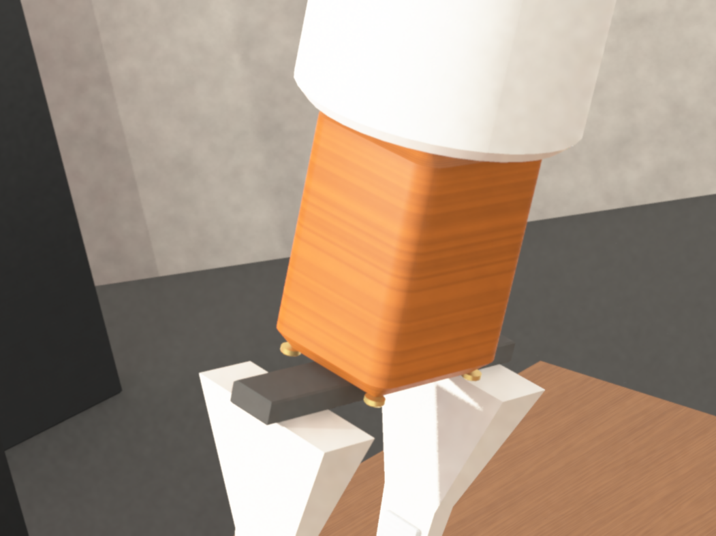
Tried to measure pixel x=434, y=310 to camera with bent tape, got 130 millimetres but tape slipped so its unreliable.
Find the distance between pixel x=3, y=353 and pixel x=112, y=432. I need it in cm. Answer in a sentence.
Between pixel x=3, y=353 and pixel x=112, y=432, the distance is 20.7 cm.
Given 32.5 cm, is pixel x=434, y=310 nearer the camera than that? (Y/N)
N
